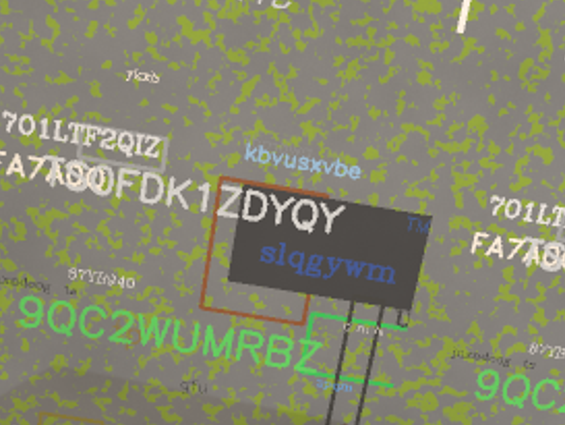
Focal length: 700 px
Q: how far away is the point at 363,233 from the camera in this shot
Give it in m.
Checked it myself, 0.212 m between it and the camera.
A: You said it's 0.212 m.
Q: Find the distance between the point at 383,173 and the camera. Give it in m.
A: The camera is 0.207 m from the point at 383,173.
